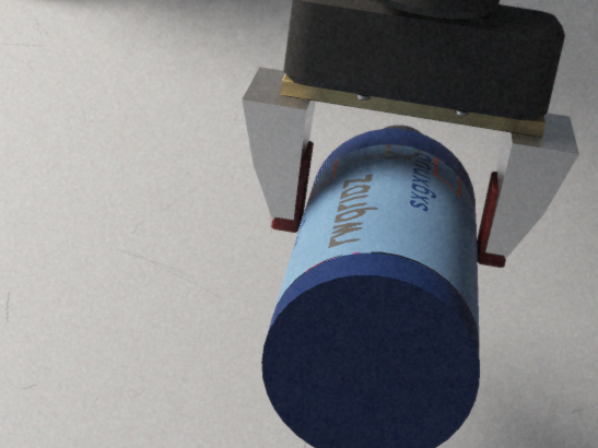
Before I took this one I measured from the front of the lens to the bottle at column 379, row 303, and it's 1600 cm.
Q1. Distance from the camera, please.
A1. That 1600 cm doesn't fit this picture. I'd estimate 34.8 cm.

